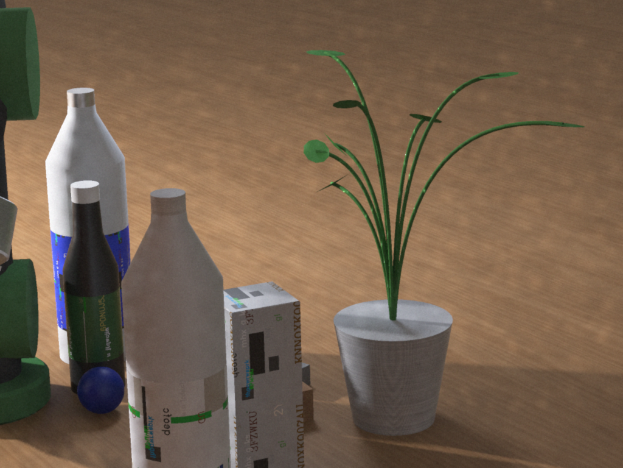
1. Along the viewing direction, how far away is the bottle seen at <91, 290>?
1.69 m
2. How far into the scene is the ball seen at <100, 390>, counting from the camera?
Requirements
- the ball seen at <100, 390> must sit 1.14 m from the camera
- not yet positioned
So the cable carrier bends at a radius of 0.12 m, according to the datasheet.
1.66 m
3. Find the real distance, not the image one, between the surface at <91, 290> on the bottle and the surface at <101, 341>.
0.06 m
